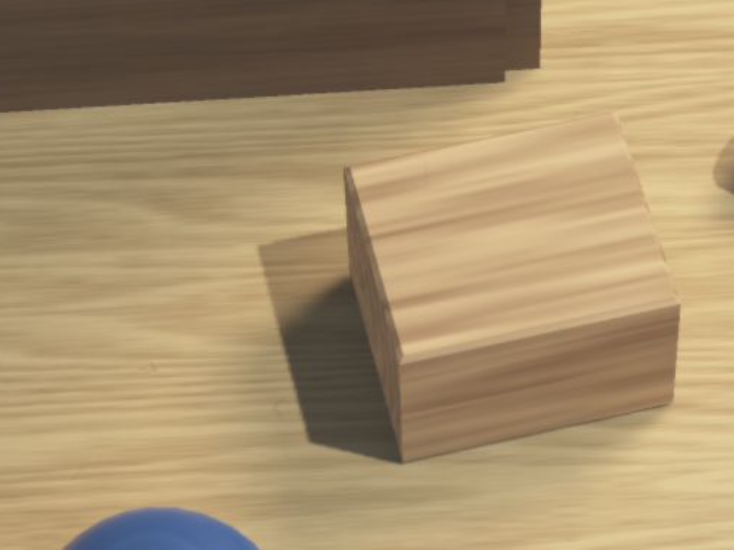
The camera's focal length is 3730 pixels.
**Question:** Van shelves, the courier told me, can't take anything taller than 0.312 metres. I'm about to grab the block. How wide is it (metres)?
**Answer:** 0.072 metres

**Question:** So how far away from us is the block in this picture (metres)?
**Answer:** 0.814 metres

